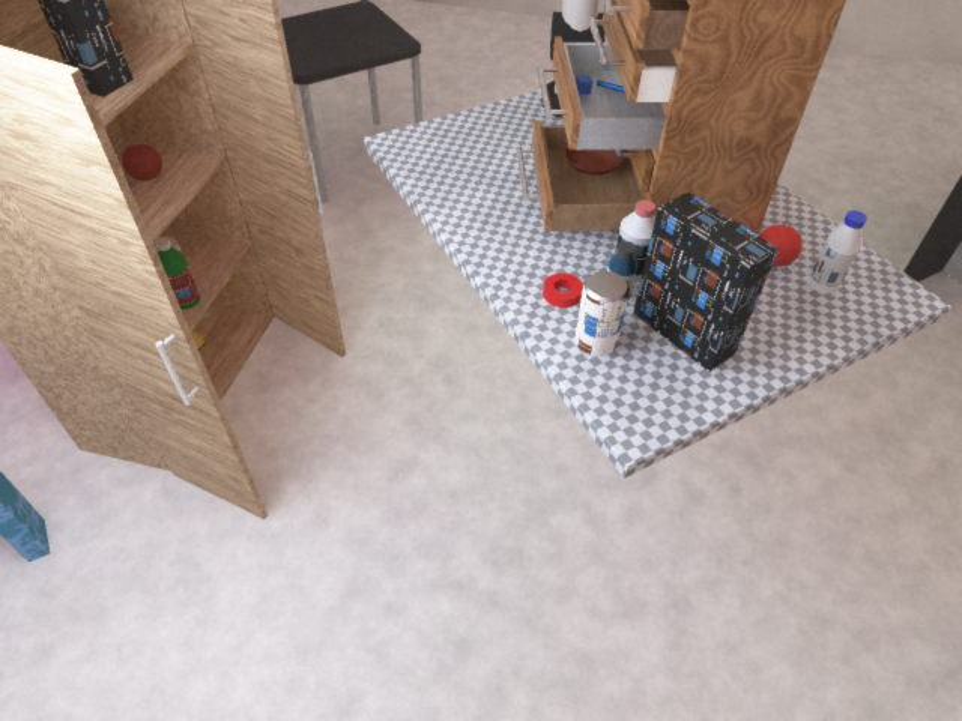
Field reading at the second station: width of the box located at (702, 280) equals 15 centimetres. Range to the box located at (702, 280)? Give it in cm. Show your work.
Actual size = 15.0 cm (from the question)
Opposite edges: (645, 260), (755, 305)
Apparent size = sqrt((755 - 645)^2 + (305 - 260)^2) = 119 px
Focal length: about 720 px
Depth = focal length * actual size / apparent size = 720 * 15.0 / 119 = 90.8 cm
